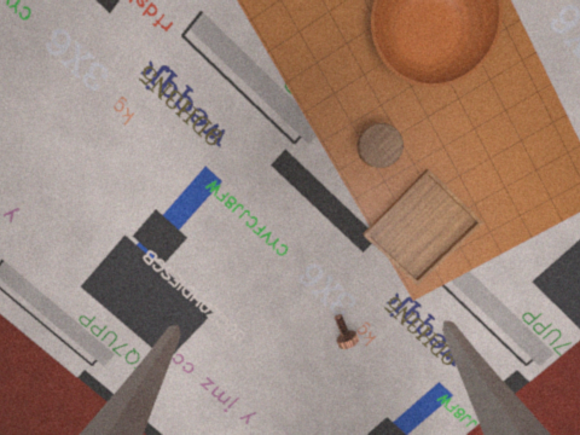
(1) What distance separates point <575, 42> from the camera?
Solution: The distance between the lens and point <575, 42> is 324mm.
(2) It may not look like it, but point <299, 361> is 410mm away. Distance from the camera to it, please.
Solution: The depth of point <299, 361> is 410mm.
